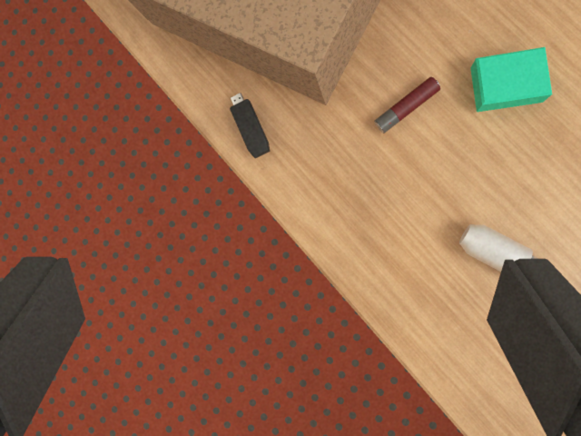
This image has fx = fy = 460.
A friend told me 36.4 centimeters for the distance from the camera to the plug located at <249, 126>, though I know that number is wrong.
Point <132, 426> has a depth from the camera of 118 centimeters.
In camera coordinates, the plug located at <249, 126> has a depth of 30.7 centimeters.
